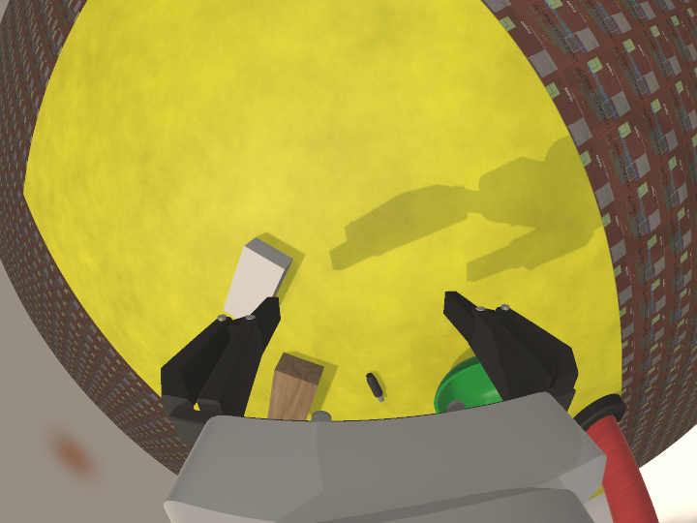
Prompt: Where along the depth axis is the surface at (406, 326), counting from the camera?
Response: 216 mm.

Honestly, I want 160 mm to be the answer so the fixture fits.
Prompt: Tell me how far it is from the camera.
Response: 216 mm.

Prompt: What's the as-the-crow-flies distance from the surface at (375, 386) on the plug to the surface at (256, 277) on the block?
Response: 143 mm.

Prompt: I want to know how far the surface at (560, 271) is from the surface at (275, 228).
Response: 221 mm.

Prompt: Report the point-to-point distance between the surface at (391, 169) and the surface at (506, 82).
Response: 97 mm.

